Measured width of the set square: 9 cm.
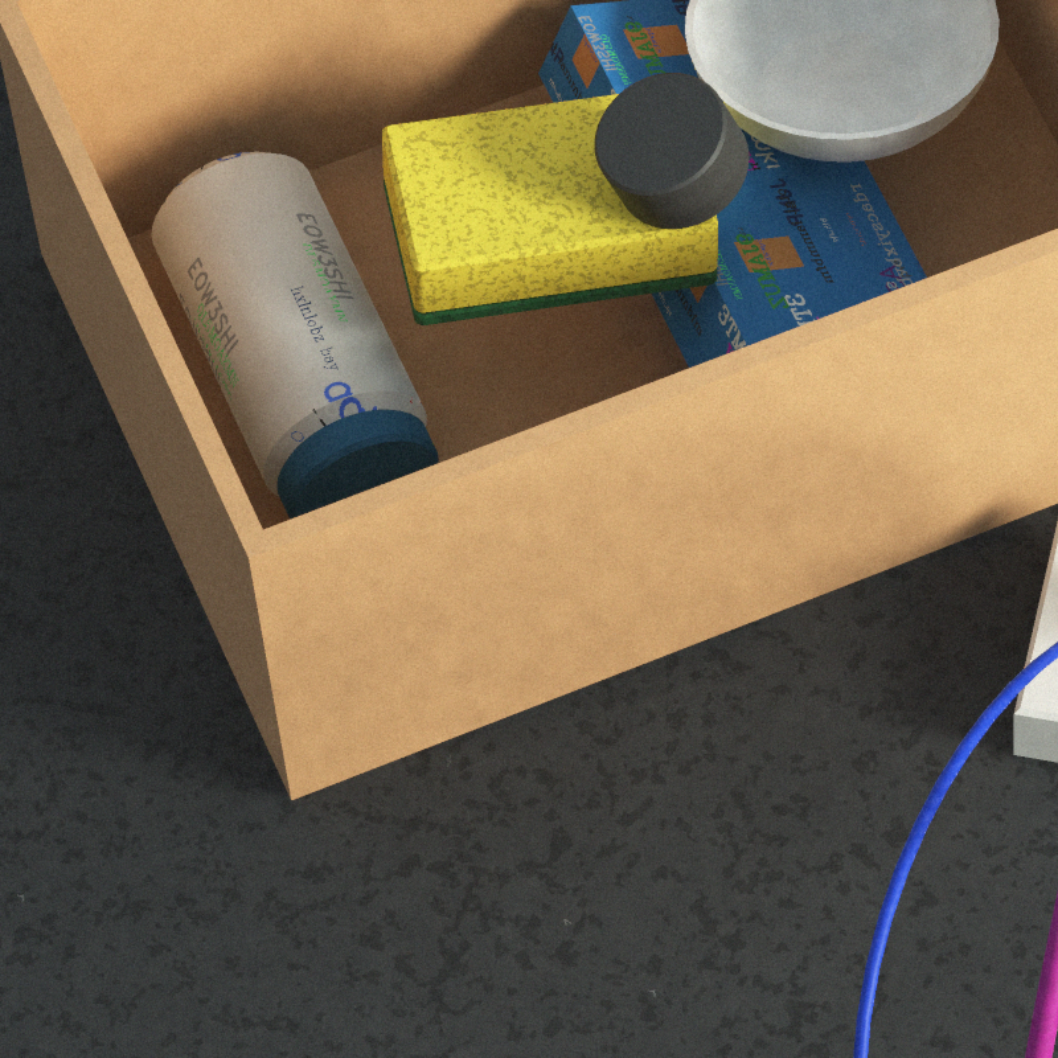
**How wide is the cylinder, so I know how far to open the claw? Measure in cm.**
approximately 5 cm

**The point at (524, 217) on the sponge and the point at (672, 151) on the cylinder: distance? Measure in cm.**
approximately 6 cm

